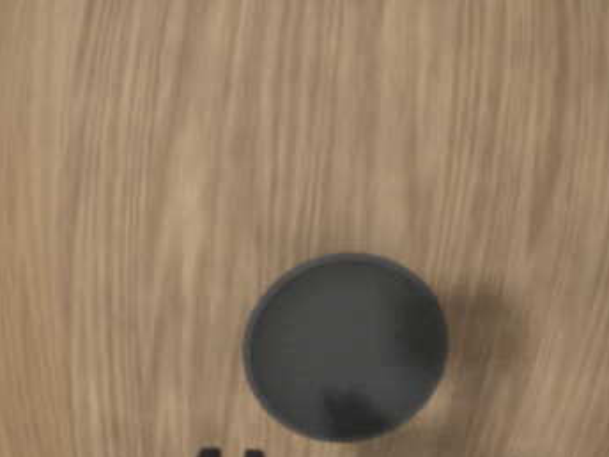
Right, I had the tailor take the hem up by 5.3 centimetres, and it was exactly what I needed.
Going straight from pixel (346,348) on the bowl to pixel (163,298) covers 9 centimetres.
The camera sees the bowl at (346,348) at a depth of 21 centimetres.
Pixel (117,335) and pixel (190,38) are 14 centimetres apart.
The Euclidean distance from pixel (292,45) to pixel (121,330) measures 15 centimetres.
